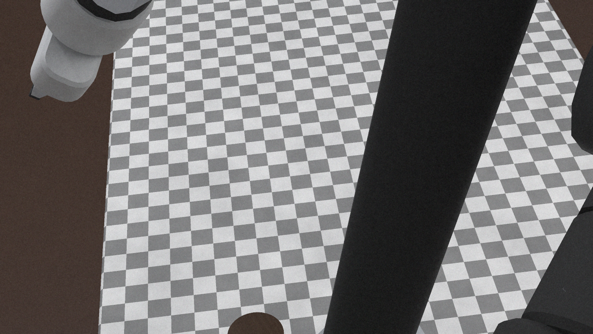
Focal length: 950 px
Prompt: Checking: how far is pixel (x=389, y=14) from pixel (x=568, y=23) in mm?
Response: Around 1373 mm, point to point.

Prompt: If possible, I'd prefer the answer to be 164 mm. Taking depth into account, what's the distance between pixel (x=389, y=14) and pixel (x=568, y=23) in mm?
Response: Straight line: 1373 mm.

